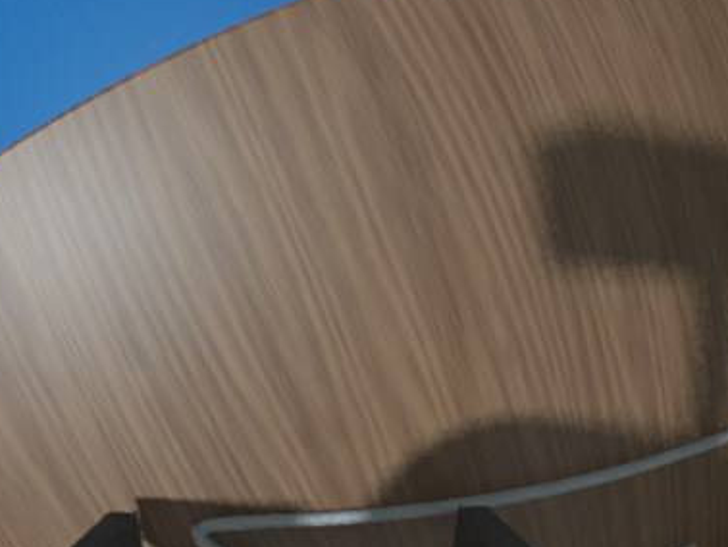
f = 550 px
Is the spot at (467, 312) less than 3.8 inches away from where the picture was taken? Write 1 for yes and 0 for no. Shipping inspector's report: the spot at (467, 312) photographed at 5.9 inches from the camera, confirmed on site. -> 0
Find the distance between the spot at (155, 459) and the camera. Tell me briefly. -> That's 5.7 inches.
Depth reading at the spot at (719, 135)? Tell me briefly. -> It's 6 inches away.
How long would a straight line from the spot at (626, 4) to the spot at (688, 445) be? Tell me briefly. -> Straight line: 5.6 inches.
